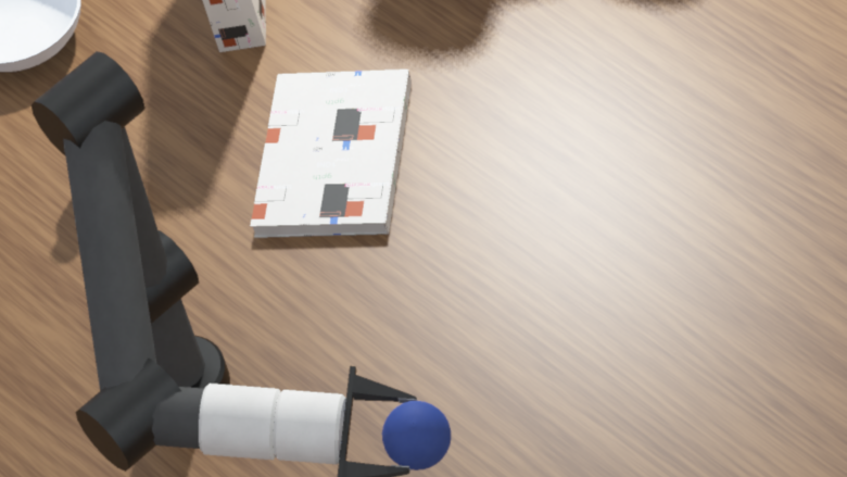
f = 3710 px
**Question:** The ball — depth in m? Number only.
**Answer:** 3.54

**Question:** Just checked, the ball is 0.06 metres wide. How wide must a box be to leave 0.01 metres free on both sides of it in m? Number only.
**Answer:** 0.08

